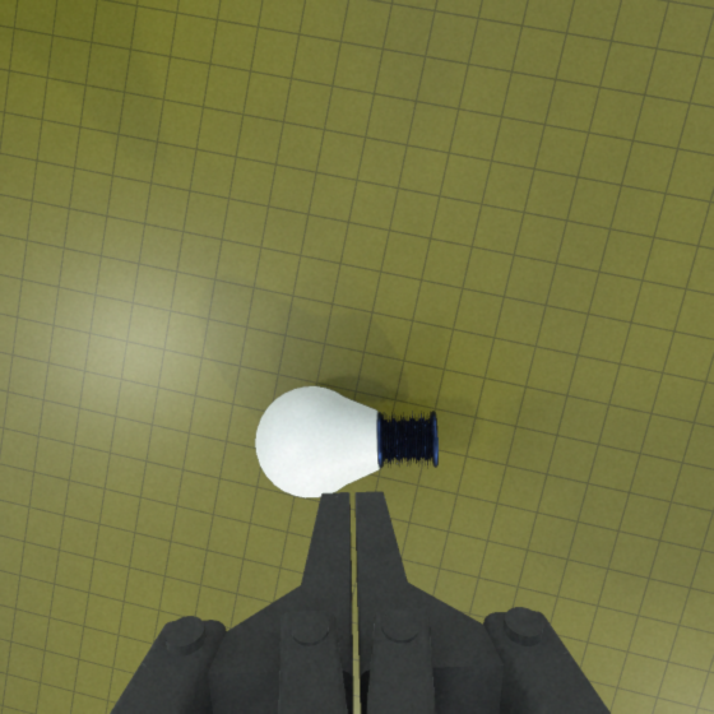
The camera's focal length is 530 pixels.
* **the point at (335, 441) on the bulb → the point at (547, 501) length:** 7.5 cm
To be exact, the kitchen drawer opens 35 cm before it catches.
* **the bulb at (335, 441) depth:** 14.3 cm
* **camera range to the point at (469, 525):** 17.2 cm
